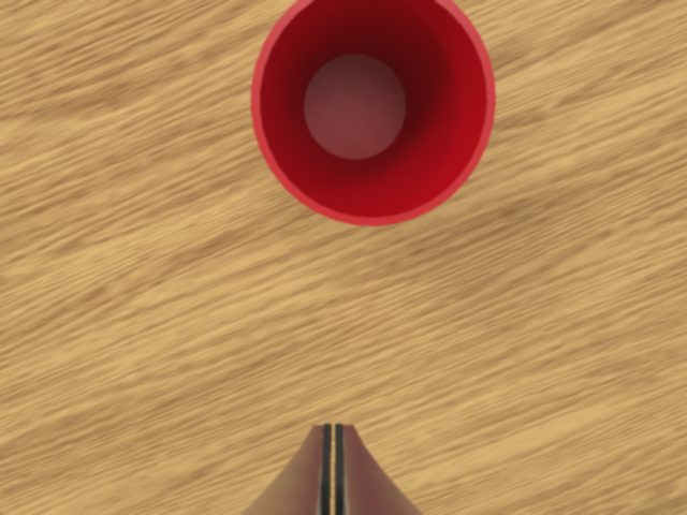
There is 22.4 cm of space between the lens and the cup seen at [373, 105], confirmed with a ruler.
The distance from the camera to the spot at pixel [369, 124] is 22.6 cm.
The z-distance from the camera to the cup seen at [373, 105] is 22.4 cm.
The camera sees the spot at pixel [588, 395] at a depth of 25.9 cm.
